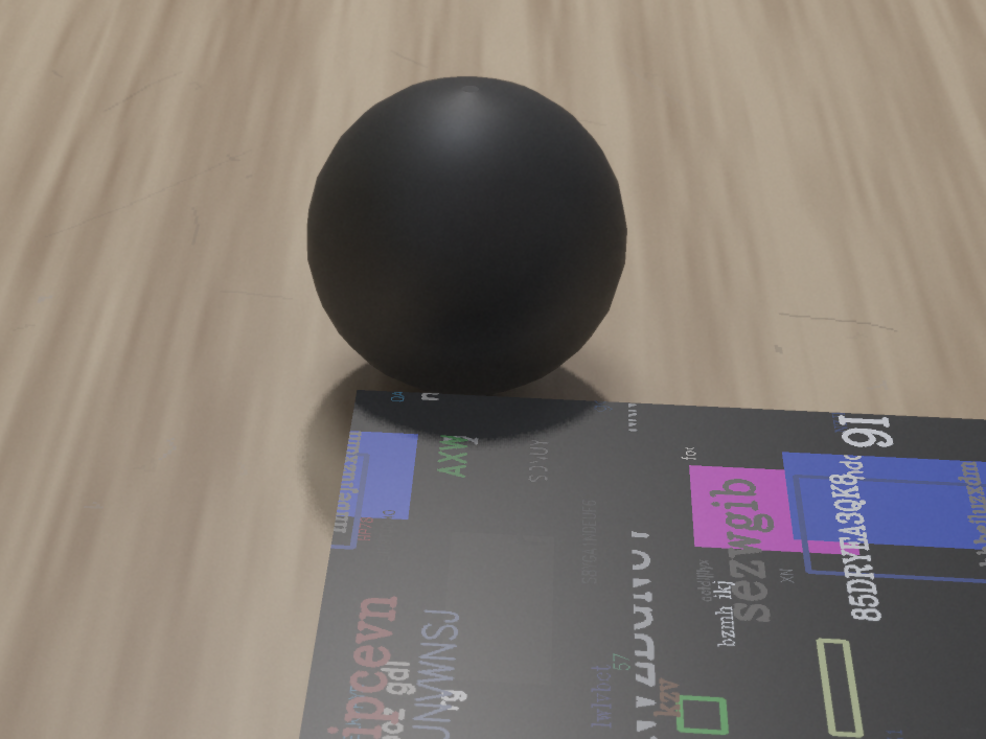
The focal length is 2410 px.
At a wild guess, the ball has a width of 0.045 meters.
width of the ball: 0.042 meters
